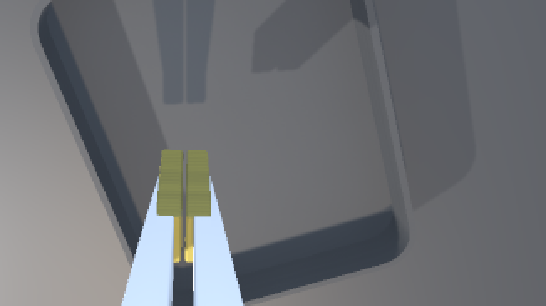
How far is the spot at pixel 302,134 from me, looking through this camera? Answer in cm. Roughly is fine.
19

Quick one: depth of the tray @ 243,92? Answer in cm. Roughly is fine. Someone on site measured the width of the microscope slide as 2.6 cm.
18

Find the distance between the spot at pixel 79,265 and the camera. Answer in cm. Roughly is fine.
20

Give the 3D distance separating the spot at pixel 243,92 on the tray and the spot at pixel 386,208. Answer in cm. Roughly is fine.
7

